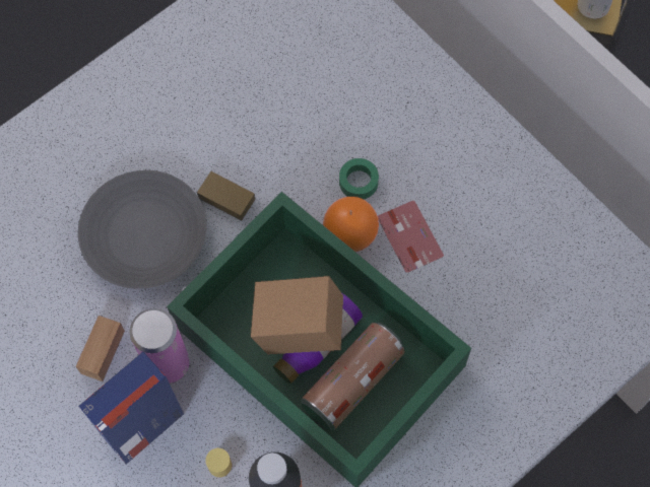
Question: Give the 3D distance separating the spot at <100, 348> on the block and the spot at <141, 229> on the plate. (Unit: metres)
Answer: 0.17

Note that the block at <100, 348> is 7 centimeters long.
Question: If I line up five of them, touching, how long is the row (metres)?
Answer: 0.35

